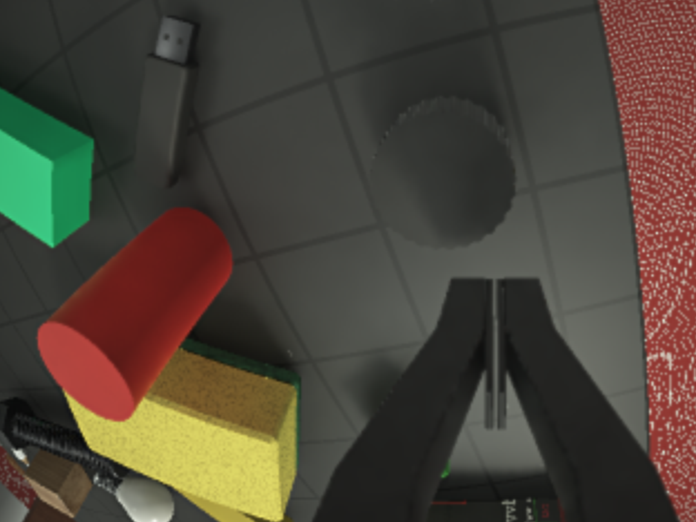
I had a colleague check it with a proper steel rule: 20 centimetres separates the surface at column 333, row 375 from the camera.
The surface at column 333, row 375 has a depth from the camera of 20 centimetres.
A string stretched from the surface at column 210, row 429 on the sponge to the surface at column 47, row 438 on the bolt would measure 19.4 centimetres.
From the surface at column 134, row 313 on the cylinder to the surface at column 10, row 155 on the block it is 9.5 centimetres.
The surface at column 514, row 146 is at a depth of 13.3 centimetres.
